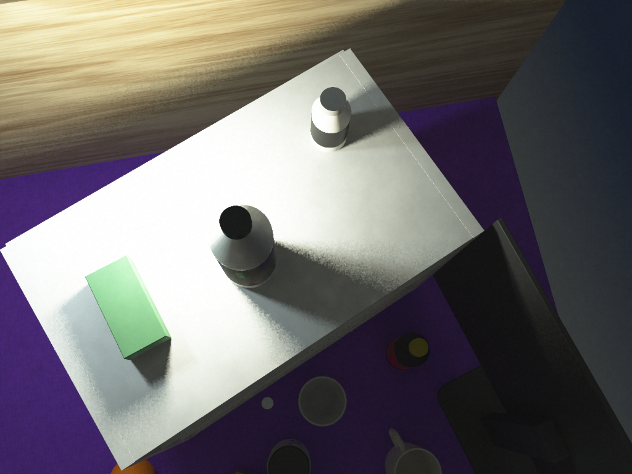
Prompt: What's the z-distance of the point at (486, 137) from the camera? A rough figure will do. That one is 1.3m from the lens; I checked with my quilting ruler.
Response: 1.3m

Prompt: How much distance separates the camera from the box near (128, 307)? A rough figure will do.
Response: 0.71m

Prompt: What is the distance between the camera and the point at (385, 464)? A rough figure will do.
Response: 1.13m

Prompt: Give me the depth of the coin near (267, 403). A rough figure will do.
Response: 1.15m

